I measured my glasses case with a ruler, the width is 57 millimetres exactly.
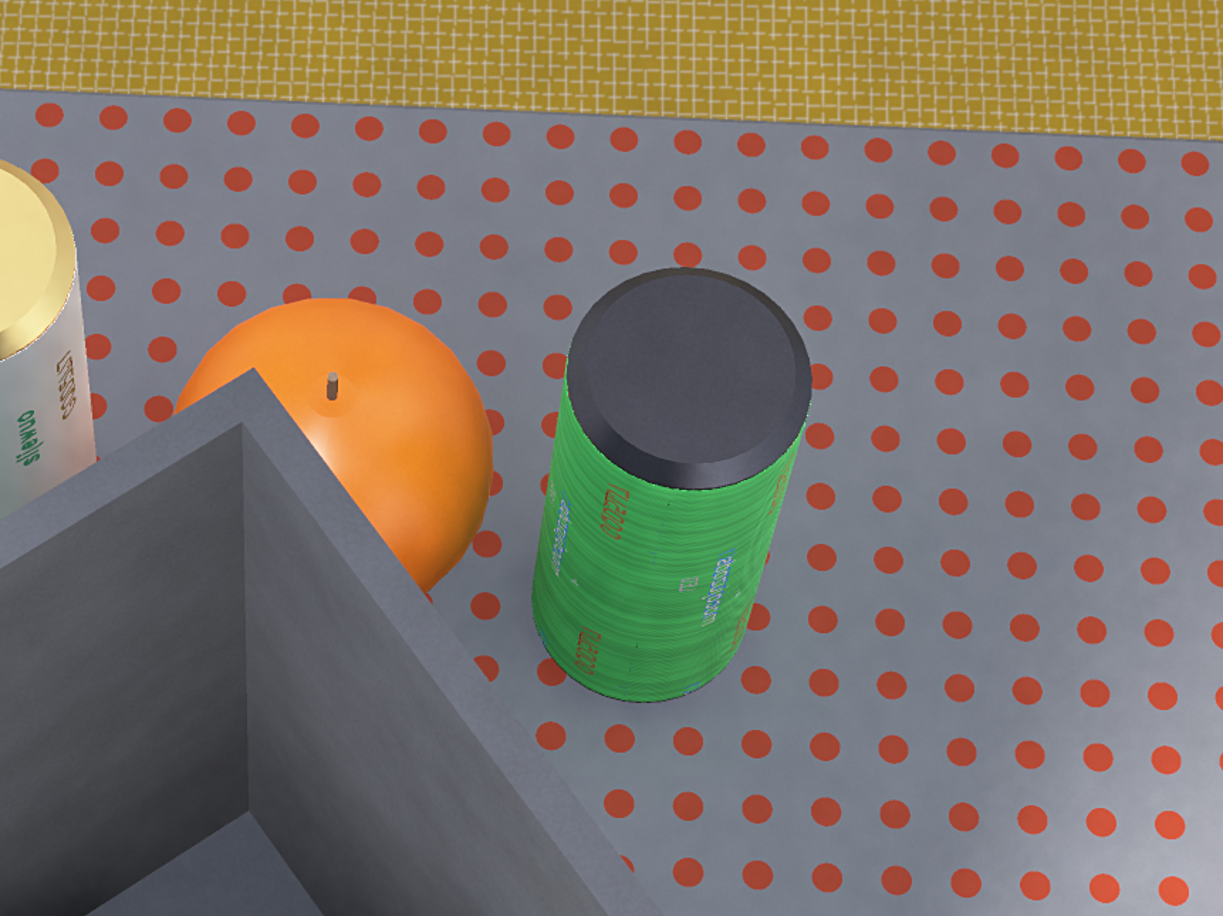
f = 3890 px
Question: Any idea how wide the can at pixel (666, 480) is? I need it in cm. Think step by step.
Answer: Distance from the camera ≈ 85.7 cm
Endpoints: (552, 457), (778, 513)
Span in the image = √((778 − 552)² + (513 − 457)²) = 233 px
Actual span = distance from the camera × span in the image ÷ focal length = 85.7 × 233 ÷ 3890 = 5.1 cm
